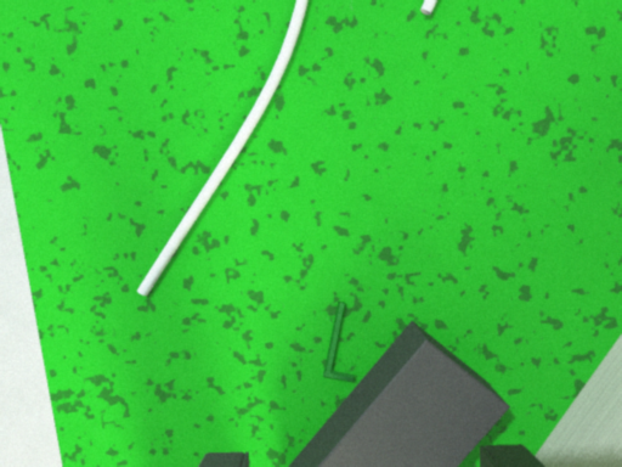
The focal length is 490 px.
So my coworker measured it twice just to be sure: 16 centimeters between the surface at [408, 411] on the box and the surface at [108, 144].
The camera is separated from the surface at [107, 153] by 20.4 centimeters.
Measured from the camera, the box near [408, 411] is 18.5 centimeters away.
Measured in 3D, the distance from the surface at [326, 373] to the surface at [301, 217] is 6.7 centimeters.
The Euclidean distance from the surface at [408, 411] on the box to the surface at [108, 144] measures 16 centimeters.
